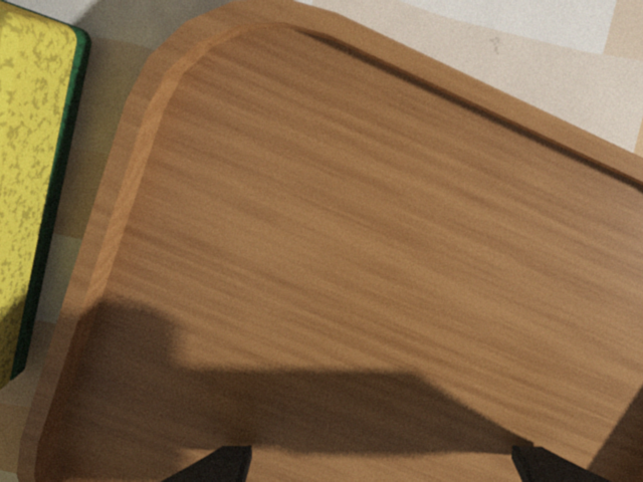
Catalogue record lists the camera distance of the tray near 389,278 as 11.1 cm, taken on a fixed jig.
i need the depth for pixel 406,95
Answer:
10.1 cm
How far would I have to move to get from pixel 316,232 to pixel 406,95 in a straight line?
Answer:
3.3 cm
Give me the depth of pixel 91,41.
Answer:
10.5 cm
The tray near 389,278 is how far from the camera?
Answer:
11.1 cm
